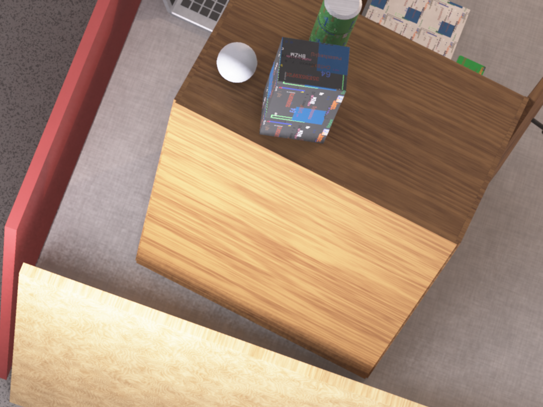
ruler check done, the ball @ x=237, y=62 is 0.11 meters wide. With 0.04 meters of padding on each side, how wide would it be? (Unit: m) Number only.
0.19

